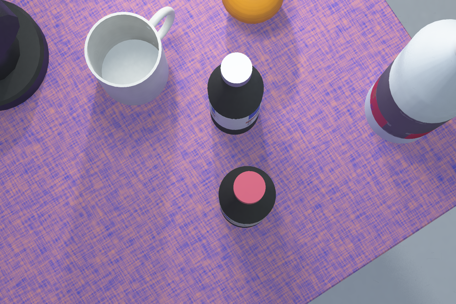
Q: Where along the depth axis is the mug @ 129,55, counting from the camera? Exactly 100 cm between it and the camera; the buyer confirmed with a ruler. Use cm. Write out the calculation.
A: Distance ≈ 100.0 cm (given)
There's nothing to calculate: the depth is 100.0 cm.
